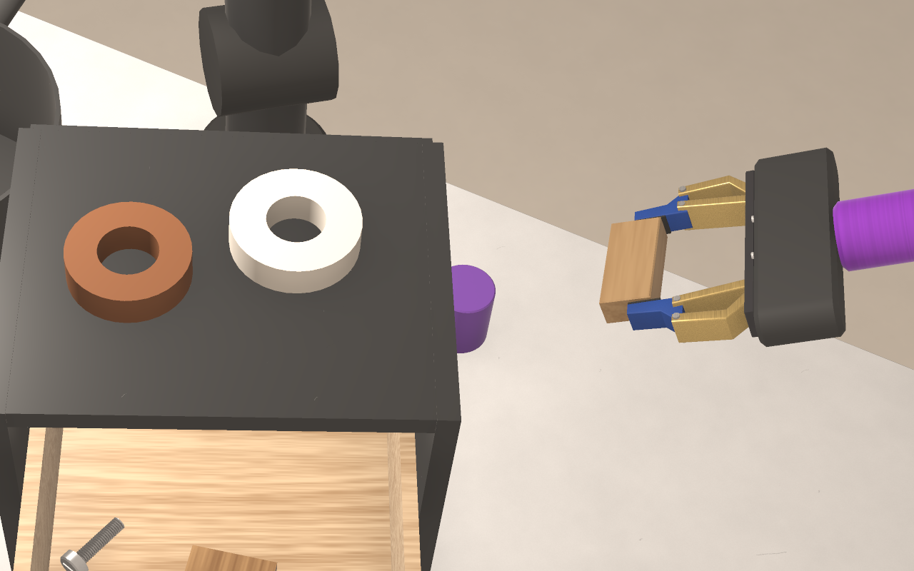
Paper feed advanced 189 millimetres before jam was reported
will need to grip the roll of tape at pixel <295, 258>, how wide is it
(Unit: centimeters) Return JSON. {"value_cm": 7}
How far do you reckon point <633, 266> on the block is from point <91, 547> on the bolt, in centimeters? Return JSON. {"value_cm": 39.1}
